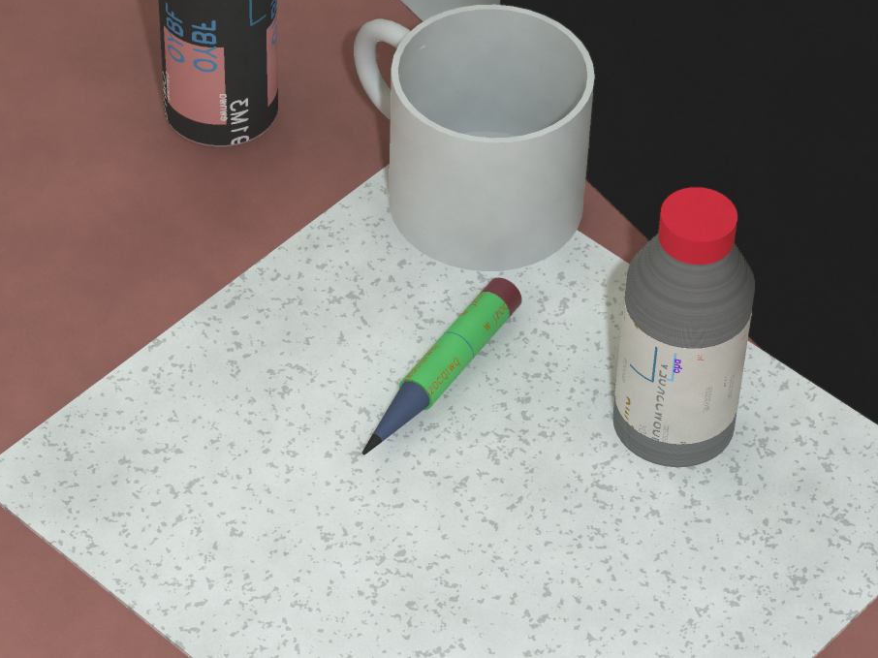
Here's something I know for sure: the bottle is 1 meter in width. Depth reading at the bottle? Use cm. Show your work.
1 meter can't be right, so I'll go by the picture.
True span ≈ 5.0 cm
Endpoints: (622, 320), (748, 334)
Apparent span = sqrt((748 - 622)^2 + (334 - 320)^2) = 127 px
Focal length ≈ 3040 px
Distance from the camera = focal length * true span / apparent span = 3040 * 5.0 / 127 = 119.7 cm
